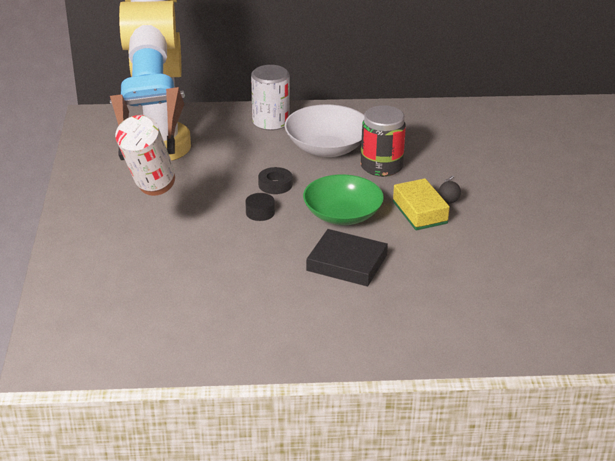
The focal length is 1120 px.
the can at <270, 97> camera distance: 2.2m
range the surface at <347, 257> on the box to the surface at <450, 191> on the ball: 0.3m
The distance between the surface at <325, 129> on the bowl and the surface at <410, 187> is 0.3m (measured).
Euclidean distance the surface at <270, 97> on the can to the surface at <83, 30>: 0.5m
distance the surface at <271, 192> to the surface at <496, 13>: 0.8m
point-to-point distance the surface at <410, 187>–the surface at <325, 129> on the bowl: 0.3m
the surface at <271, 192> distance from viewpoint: 2.1m
